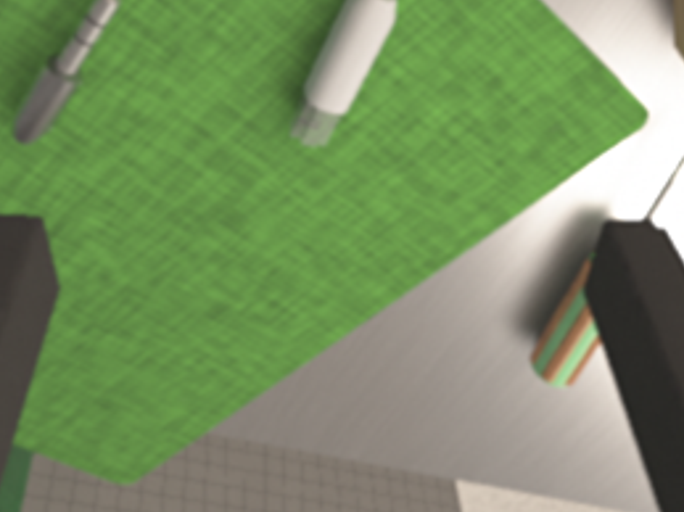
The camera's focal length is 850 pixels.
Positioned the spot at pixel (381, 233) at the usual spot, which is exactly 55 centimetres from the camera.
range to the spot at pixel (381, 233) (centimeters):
55
